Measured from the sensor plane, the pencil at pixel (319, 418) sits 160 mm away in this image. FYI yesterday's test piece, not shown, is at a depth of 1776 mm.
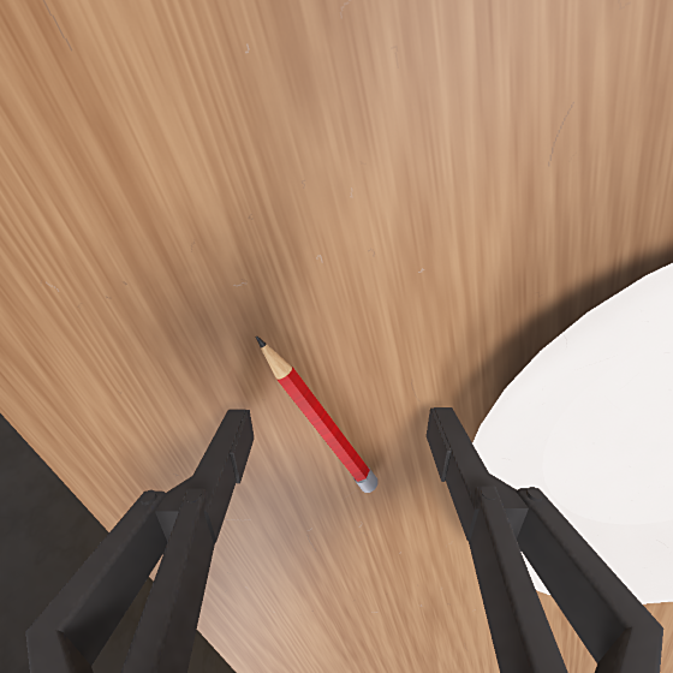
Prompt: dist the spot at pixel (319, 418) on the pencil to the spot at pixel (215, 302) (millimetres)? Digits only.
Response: 74

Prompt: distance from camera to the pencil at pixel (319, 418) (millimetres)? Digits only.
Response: 160

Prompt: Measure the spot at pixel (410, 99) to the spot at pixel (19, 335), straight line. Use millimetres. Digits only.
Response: 198

